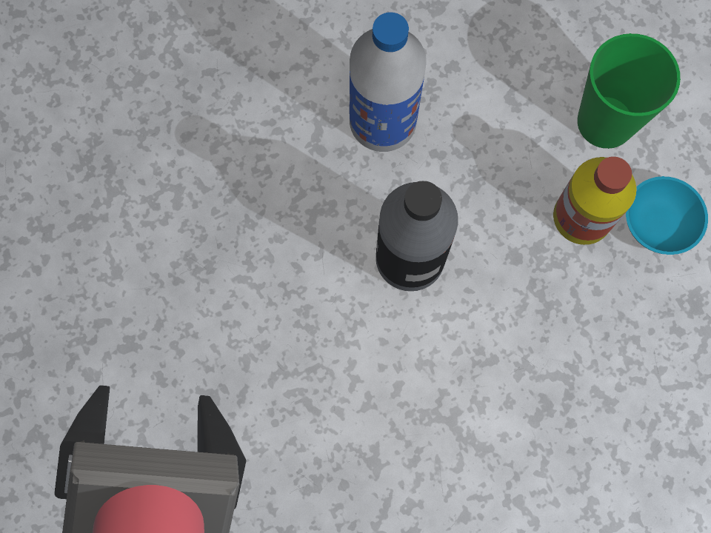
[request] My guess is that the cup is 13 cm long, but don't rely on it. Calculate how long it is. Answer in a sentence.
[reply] I'd put the cup at 11.5 cm.
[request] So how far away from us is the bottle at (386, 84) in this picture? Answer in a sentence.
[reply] I'd say 86.1 cm.
